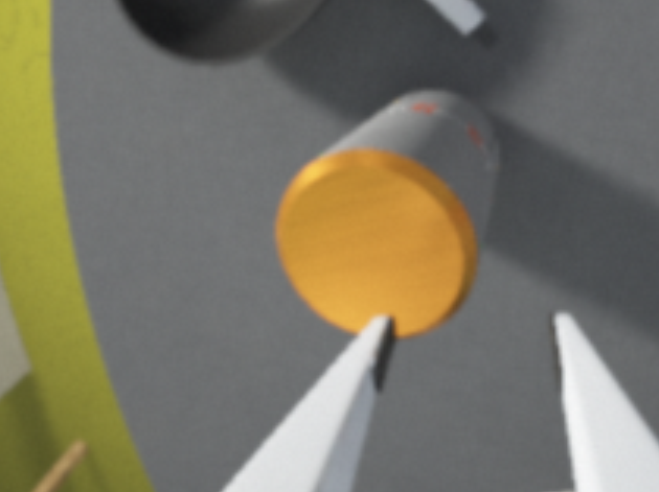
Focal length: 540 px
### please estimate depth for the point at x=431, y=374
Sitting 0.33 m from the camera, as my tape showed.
0.33 m

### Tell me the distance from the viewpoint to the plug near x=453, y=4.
Approx. 0.223 m

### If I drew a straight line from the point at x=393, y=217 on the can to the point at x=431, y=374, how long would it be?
Approx. 0.199 m

